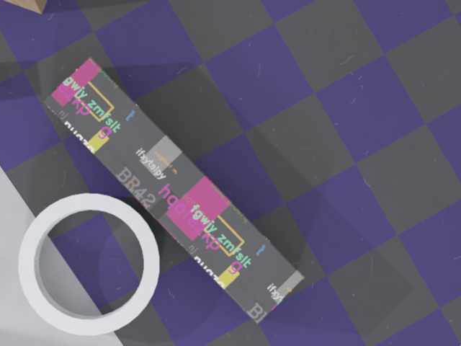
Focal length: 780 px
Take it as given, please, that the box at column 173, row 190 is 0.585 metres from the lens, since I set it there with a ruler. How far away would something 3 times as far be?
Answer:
1.755 metres.
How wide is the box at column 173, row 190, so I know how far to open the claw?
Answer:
0.049 metres.
